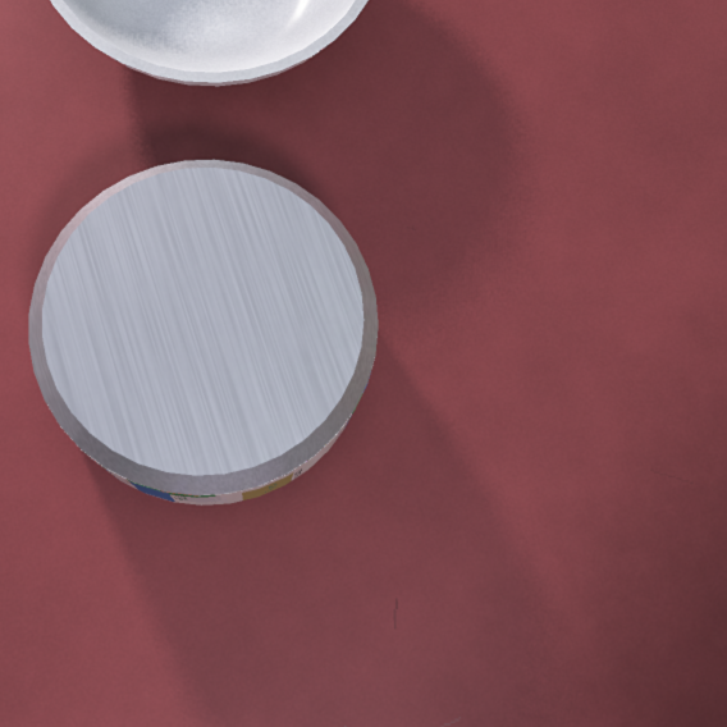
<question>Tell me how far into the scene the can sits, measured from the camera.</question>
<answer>231 mm.</answer>
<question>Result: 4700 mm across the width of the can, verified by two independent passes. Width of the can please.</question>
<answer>That 4700 mm doesn't fit this picture. I'd estimate 84 mm.</answer>
